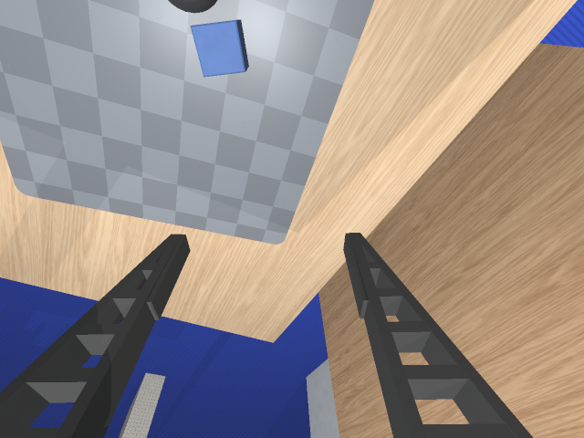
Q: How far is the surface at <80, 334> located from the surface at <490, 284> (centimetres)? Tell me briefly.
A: About 54.7 cm, straight-line.
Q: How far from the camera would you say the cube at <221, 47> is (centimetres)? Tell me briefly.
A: Close to 28.2 cm.
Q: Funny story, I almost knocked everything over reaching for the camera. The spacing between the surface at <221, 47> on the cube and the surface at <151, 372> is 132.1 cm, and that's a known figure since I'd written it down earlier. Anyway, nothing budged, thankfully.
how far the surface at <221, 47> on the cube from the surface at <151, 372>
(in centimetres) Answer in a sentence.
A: I'll go with the given 132.1 cm.
